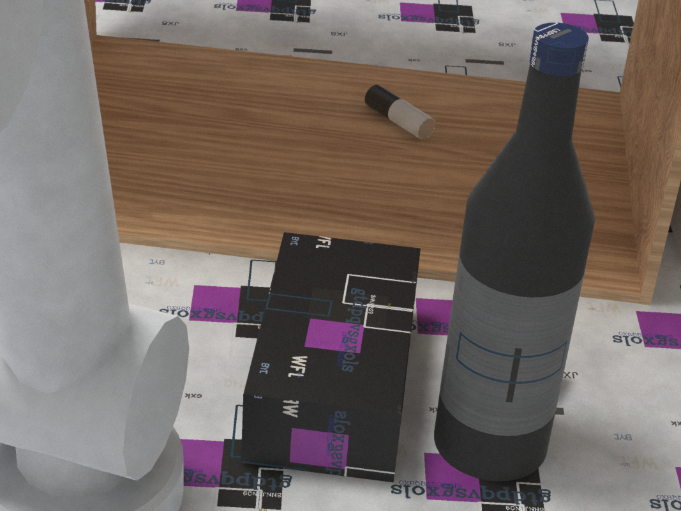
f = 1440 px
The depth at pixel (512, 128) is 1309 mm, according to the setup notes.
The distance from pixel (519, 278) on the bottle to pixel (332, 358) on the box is 154 mm.
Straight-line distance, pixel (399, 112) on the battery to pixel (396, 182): 90 mm.
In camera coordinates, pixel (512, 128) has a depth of 1309 mm.
